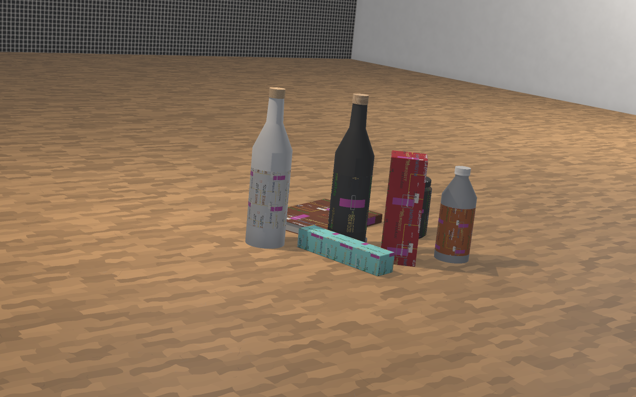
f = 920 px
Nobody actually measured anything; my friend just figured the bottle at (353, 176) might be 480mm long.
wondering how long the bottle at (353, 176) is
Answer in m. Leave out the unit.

0.27

